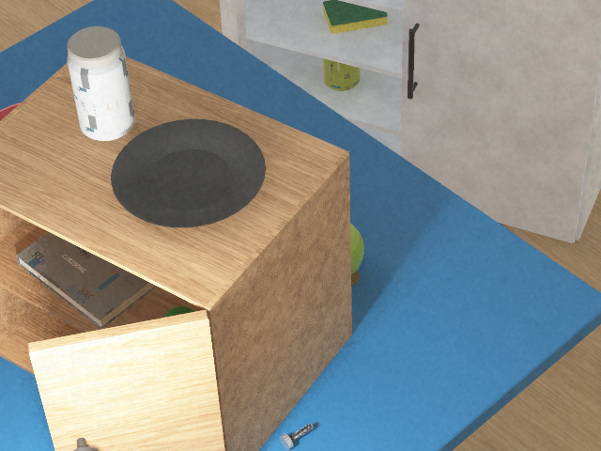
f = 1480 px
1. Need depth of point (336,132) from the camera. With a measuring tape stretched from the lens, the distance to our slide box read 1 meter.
2.12 meters
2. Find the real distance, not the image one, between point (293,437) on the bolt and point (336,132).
0.54 meters
